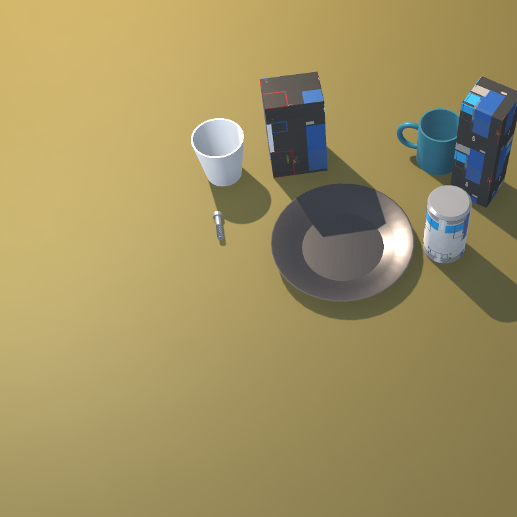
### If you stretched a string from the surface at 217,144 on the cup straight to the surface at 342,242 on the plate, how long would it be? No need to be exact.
27 centimetres.

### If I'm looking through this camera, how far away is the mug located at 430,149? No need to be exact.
148 centimetres.

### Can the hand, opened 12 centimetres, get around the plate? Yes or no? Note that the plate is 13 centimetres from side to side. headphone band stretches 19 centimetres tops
No.

